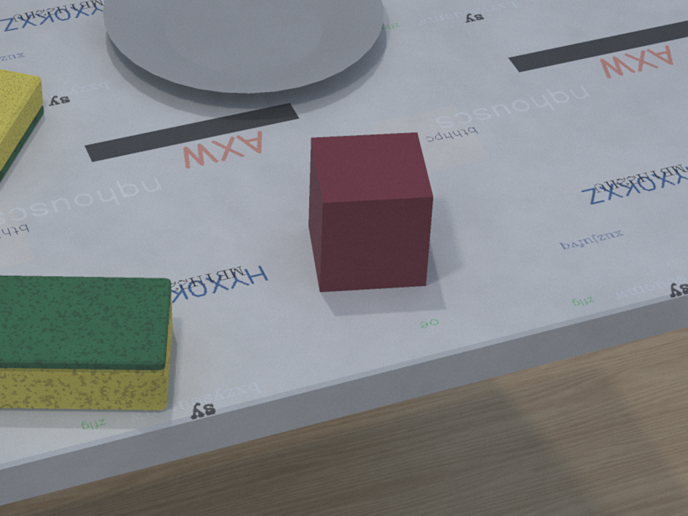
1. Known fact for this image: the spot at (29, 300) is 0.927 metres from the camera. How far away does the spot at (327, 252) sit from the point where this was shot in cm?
96.9 centimeters
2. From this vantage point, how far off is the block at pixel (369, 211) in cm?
95.5 centimeters
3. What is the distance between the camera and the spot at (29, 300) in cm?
92.7 centimeters
